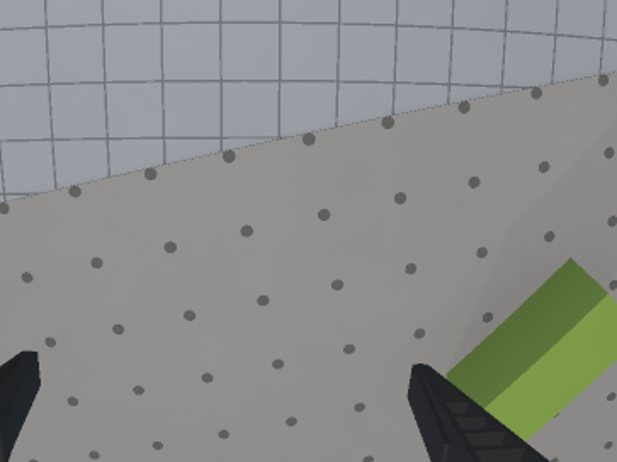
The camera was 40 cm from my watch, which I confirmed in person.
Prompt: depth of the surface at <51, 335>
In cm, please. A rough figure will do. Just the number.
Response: 31

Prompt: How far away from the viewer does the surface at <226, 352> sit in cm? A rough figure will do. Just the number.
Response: 32

